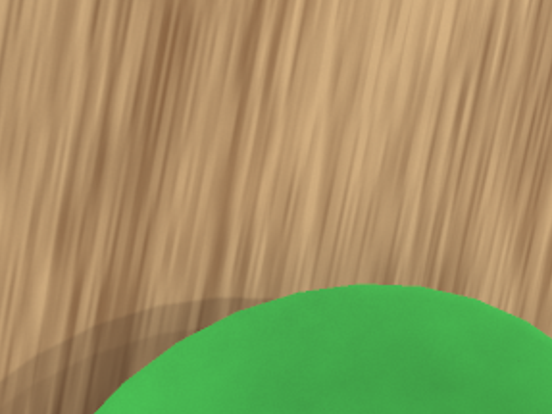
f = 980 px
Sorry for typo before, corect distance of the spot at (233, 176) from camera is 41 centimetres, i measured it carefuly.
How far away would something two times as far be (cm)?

82 centimetres

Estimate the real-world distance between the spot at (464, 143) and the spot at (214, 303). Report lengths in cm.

approx. 12.7 centimetres

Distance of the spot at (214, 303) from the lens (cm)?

approx. 41.3 centimetres

